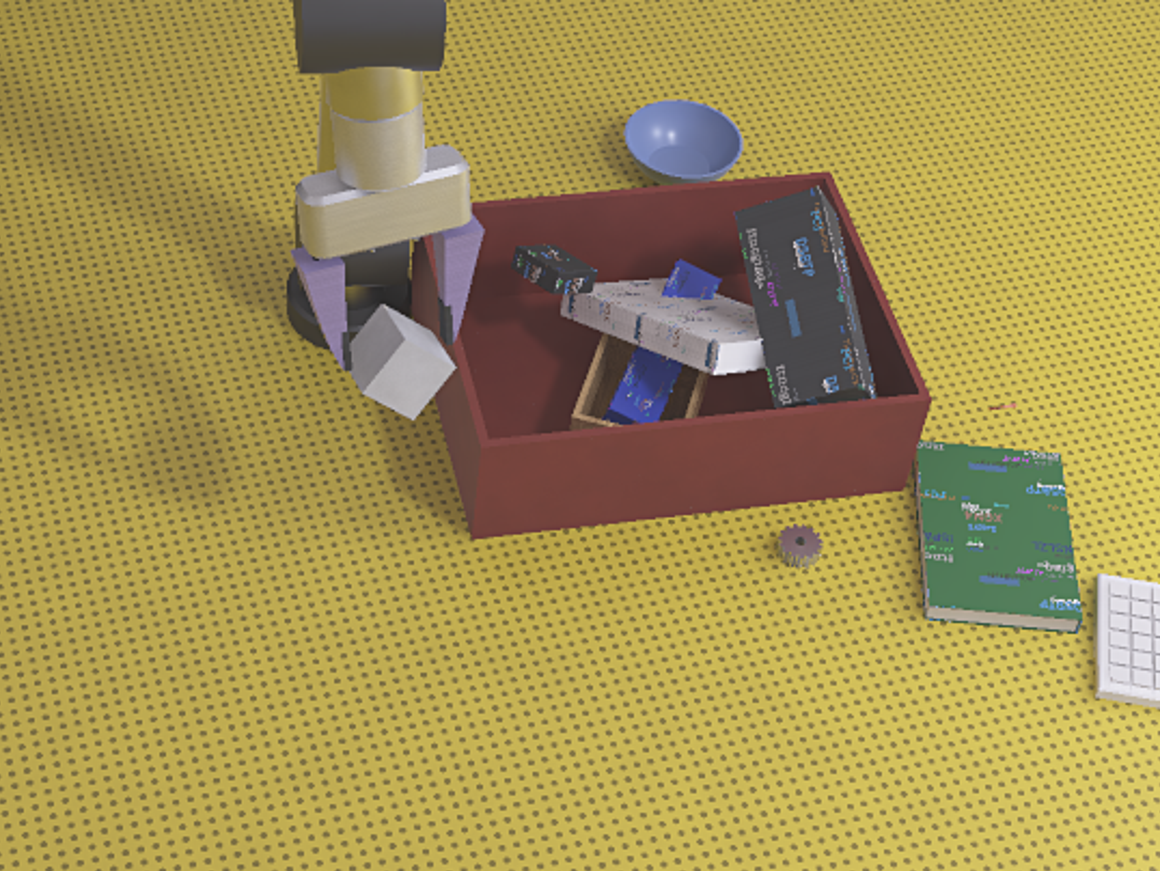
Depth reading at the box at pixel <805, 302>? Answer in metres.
2.03 m
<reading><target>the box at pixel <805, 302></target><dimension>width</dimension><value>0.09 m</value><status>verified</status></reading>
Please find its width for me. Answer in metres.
0.09 m
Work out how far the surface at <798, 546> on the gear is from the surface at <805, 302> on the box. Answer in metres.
0.22 m
